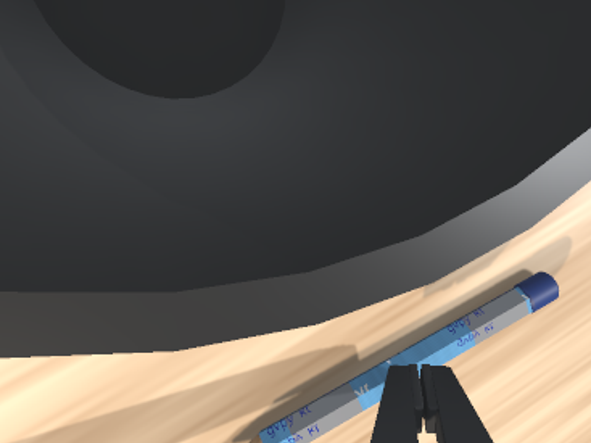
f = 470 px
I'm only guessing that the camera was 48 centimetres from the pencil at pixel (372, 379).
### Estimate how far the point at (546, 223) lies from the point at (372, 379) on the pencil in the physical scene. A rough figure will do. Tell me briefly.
Estimated: 8 centimetres.

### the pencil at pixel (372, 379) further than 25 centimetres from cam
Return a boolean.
False

